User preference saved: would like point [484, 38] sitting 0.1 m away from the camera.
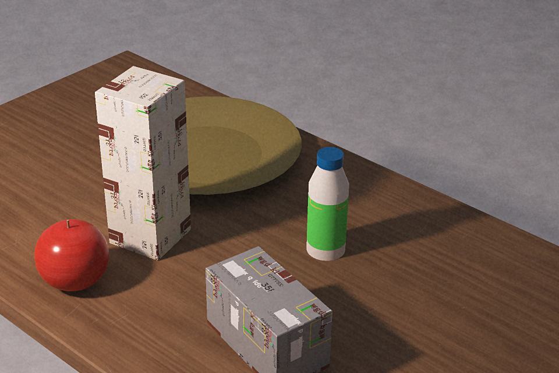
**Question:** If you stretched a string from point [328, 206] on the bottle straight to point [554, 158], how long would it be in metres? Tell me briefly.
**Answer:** About 1.975 m.

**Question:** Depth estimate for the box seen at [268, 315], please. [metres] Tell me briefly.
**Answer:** Maybe 1.017 m.

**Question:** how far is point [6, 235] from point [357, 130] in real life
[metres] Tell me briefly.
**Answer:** Close to 1.966 m.

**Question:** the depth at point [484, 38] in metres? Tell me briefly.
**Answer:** 3.666 m, roughly.

